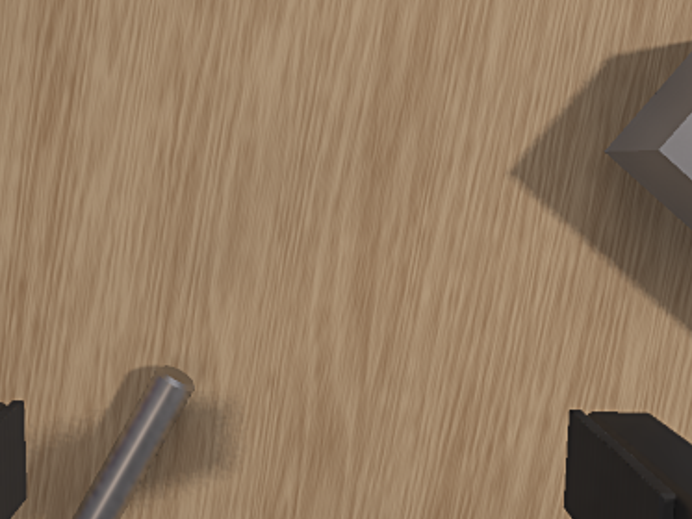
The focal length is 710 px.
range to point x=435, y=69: 21 cm
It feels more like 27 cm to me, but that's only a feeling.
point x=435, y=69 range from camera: 21 cm
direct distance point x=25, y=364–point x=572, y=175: 17 cm
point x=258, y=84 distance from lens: 20 cm
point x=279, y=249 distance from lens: 21 cm
